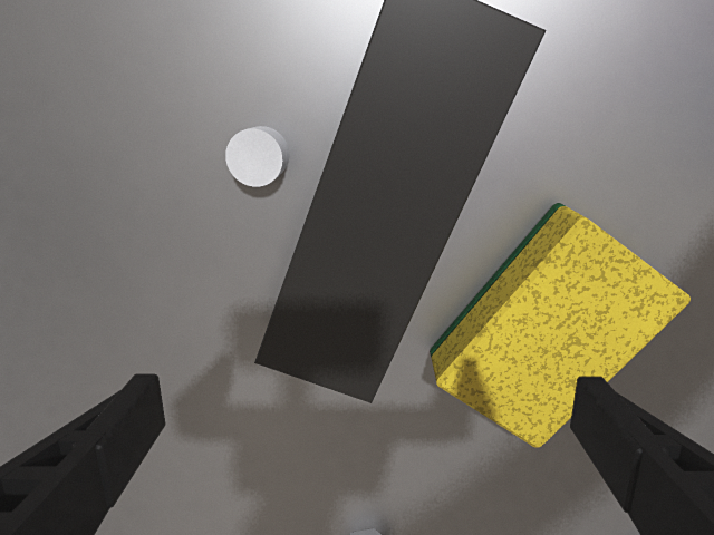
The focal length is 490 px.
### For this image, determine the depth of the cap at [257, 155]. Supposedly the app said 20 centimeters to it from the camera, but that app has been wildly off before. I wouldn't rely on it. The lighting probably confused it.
20.4 centimeters

